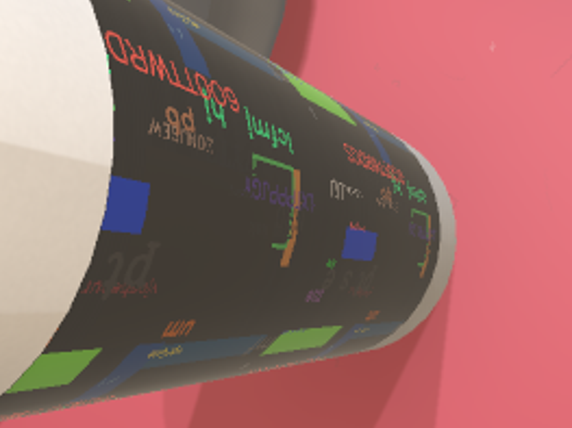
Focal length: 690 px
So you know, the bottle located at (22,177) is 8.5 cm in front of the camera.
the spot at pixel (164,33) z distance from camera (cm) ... 11.4
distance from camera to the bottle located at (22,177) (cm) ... 8.5
